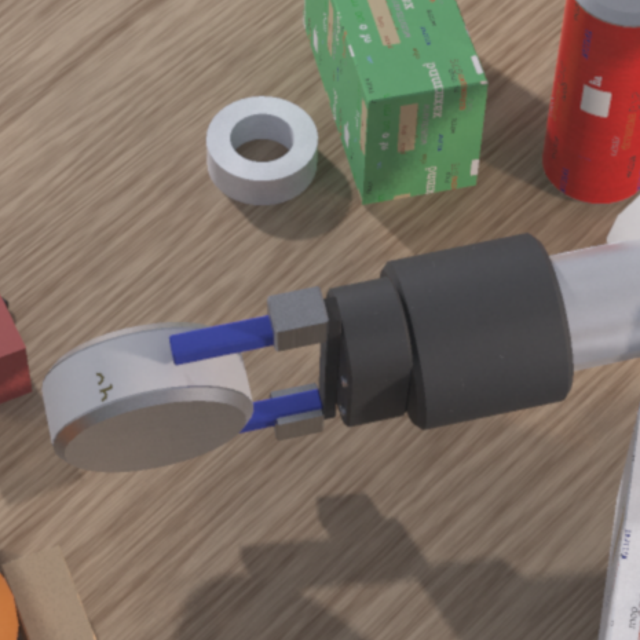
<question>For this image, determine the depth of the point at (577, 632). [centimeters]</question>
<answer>About 97 centimeters.</answer>
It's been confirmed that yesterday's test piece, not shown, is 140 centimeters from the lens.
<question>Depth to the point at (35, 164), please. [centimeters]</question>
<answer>About 111.9 centimeters.</answer>
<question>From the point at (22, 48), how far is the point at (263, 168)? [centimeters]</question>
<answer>About 16.1 centimeters.</answer>
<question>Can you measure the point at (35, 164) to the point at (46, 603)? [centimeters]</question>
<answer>About 26.3 centimeters.</answer>
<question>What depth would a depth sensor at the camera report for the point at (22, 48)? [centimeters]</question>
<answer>About 116.6 centimeters.</answer>
